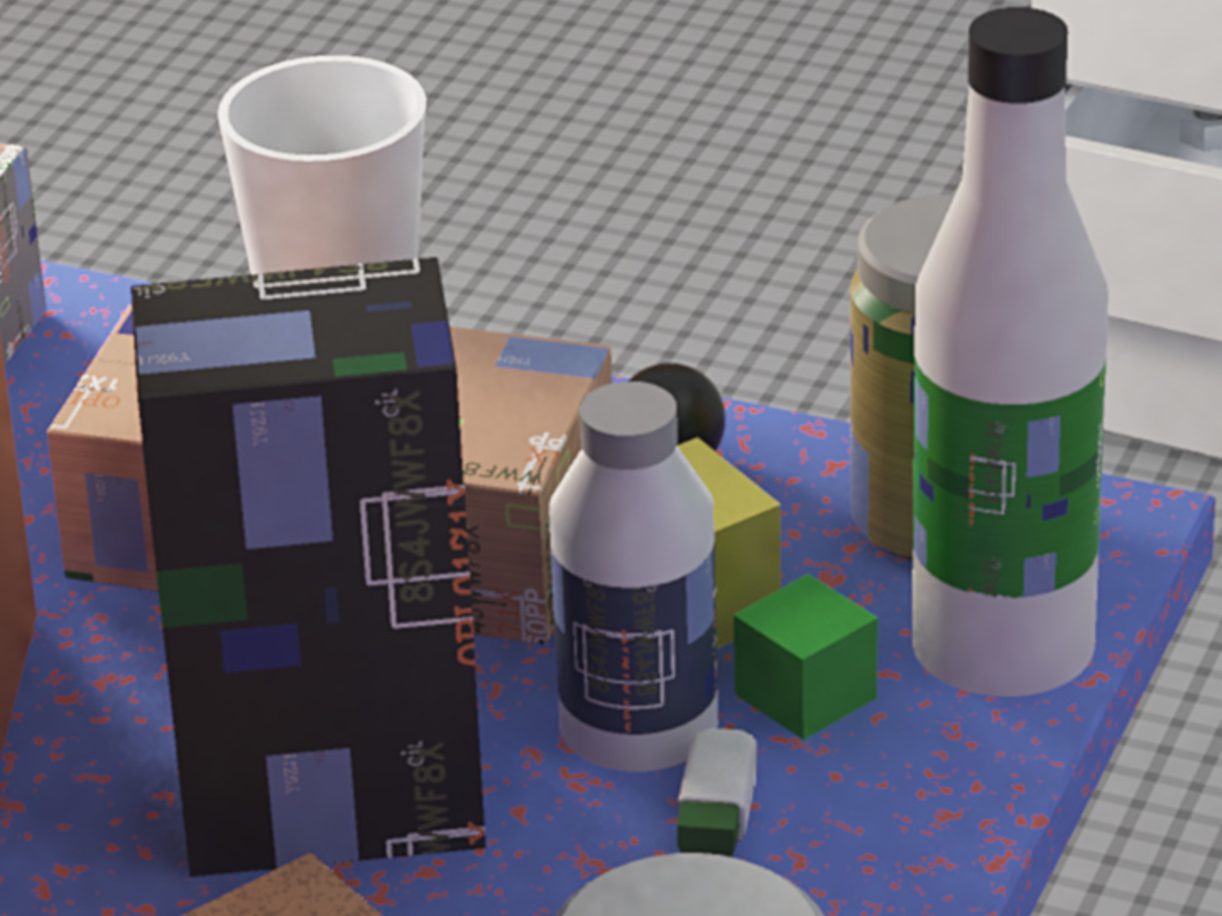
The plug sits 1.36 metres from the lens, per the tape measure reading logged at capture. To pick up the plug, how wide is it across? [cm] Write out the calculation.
Depth ≈ 136.0 cm (given)
Opposite edges: (681, 786), (751, 799)
Span in pixels = √((751 − 681)² + (799 − 786)²) = 71 px
Focal length ≈ 4340 px
True span = depth × span in pixels / focal length = 136.0 × 71 / 4340 = 2.2 cm
